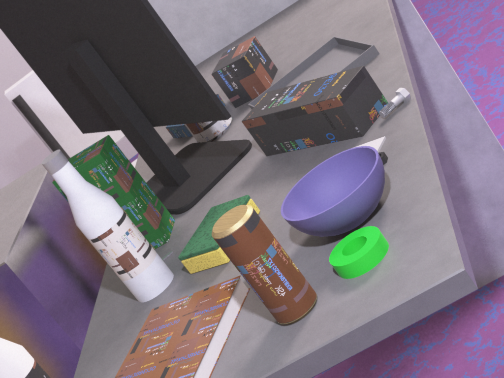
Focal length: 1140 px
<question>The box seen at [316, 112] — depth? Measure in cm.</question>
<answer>about 156.2 centimeters</answer>
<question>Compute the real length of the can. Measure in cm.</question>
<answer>about 14 centimeters</answer>
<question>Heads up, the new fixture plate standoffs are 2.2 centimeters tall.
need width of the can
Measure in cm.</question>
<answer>about 5.2 centimeters</answer>
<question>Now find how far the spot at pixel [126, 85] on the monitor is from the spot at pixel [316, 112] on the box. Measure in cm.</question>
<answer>about 33.1 centimeters</answer>
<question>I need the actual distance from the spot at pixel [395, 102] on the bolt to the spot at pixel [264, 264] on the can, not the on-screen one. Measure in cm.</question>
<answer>about 43.1 centimeters</answer>
